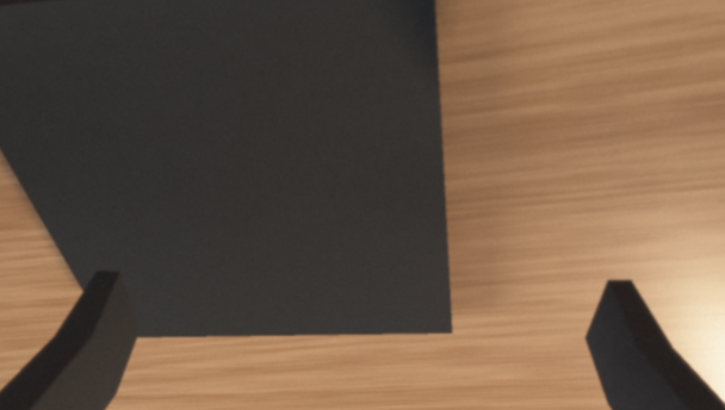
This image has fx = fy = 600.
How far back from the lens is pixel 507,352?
18.8 centimeters

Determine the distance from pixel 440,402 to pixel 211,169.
12 centimeters

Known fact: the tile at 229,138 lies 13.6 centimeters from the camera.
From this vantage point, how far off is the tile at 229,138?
13.6 centimeters

